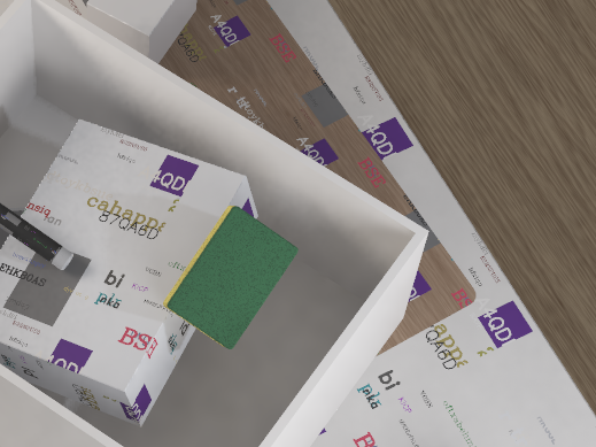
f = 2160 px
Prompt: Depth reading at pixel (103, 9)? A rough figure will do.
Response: 1.9 metres from the camera.

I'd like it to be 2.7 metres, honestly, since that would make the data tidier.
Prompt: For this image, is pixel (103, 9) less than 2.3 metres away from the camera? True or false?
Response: True

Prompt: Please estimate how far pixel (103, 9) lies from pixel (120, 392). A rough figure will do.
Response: The distance is about 0.4 metres.

